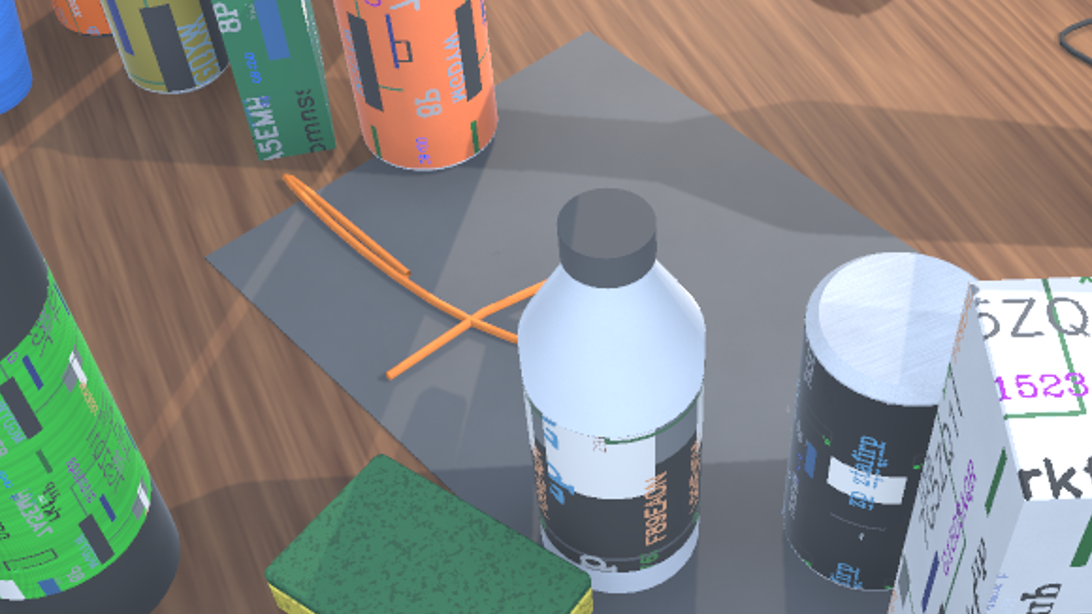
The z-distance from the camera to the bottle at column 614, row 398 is 17.6 inches.
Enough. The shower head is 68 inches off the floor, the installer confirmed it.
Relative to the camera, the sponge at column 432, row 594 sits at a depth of 20.2 inches.
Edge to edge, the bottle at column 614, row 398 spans 2.3 inches.
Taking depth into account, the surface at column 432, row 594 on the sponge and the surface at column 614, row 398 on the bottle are 4.6 inches apart.
